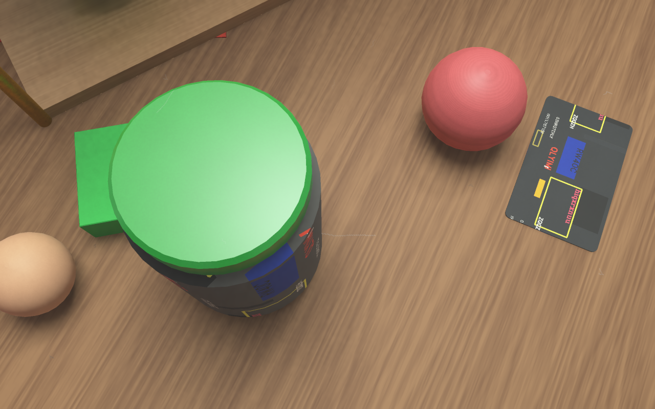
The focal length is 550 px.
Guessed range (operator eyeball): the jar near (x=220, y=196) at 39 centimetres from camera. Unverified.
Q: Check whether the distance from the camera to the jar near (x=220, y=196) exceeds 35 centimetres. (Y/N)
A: N
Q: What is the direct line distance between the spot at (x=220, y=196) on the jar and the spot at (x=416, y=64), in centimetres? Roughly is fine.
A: The distance from the spot at (x=220, y=196) on the jar to the spot at (x=416, y=64) is 20 centimetres.
